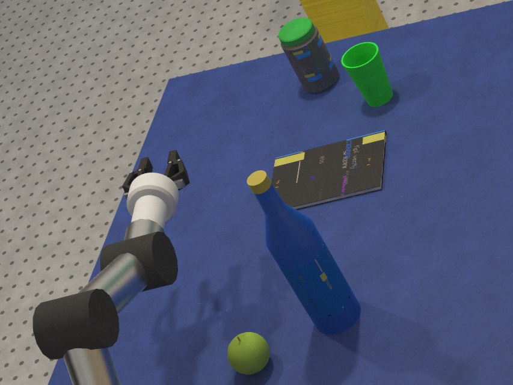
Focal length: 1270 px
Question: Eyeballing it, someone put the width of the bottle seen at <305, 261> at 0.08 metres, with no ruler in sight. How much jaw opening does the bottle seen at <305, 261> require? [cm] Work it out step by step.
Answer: Depth ≈ 183.2 cm
Edge pixels: (277, 264), (321, 238)
Apparent size = sqrt((321 - 277)^2 + (264 - 238)^2) = 51 px
True size = depth * apparent size / focal length = 183.2 * 51 / 1270 = 7.4 cm
